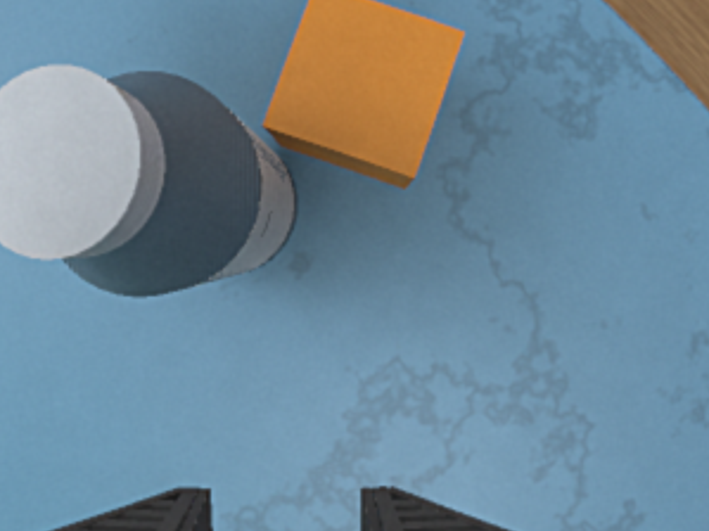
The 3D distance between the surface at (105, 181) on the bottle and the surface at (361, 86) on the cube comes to 0.113 m.
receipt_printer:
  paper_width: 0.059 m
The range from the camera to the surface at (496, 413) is 0.248 m.
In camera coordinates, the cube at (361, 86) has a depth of 0.199 m.
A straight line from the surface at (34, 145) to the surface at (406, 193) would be 0.161 m long.
